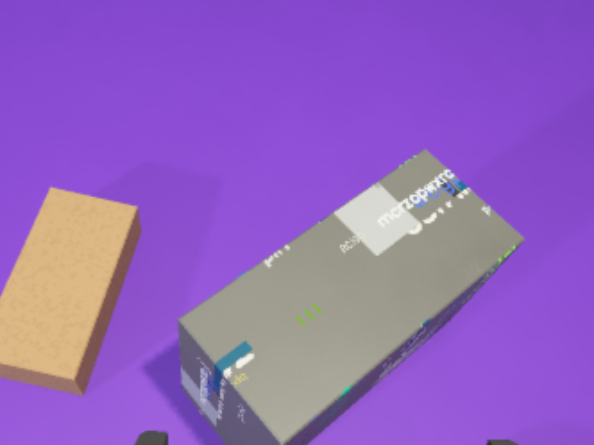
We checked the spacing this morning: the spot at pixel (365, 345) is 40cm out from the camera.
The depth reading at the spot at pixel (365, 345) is 40cm.
